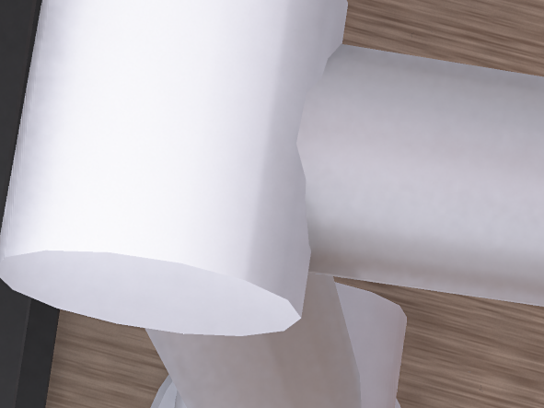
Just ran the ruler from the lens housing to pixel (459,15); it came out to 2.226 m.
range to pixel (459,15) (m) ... 2.226
